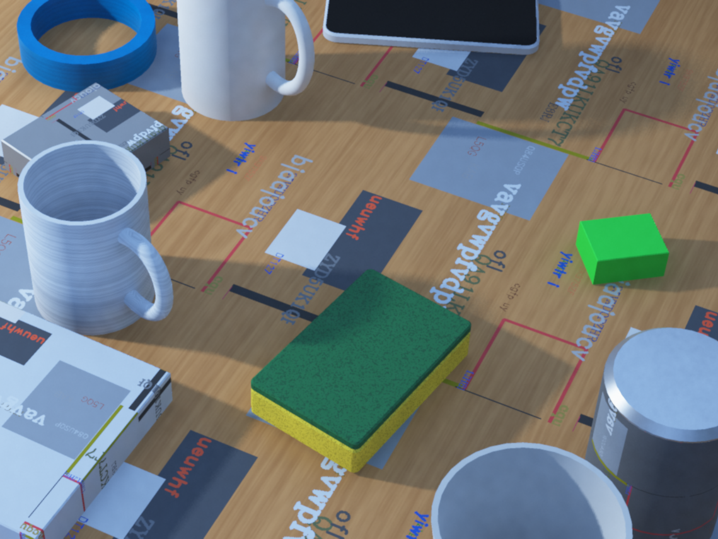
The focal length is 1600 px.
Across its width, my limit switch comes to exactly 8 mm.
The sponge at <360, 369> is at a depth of 886 mm.
